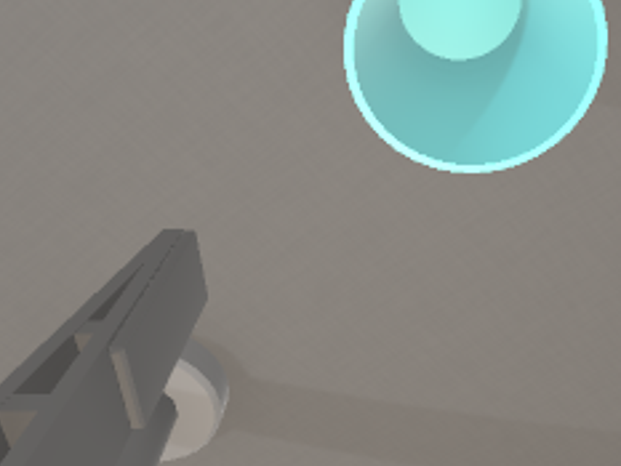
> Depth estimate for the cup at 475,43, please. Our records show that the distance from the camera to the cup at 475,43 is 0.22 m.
0.22 m
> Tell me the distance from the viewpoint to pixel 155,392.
roughly 0.085 m
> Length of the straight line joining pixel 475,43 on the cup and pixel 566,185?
roughly 0.072 m
